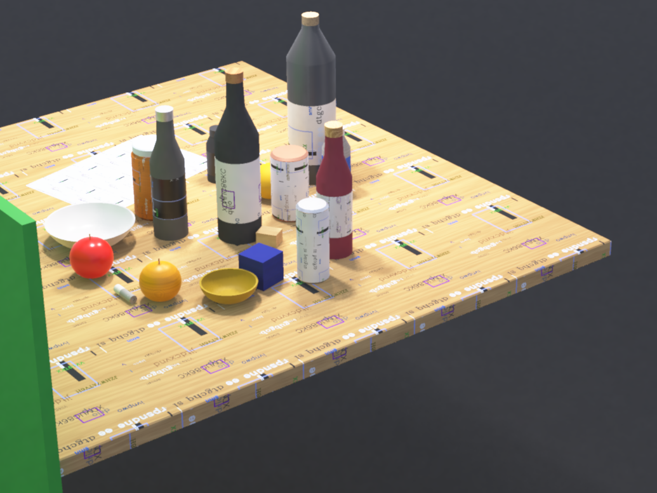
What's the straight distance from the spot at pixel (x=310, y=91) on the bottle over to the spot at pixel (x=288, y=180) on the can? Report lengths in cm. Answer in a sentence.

That's roughly 19 centimeters.

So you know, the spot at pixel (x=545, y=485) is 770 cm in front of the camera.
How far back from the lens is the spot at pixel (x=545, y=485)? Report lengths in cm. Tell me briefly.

From what you told me, 770 centimeters.

